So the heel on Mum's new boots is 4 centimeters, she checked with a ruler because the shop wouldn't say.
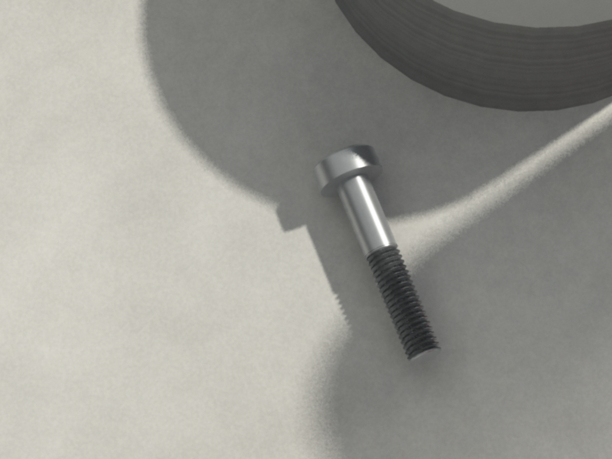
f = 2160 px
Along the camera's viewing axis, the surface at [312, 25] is 51 centimeters out.
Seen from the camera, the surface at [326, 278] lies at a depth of 49 centimeters.
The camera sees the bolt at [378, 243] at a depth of 48 centimeters.
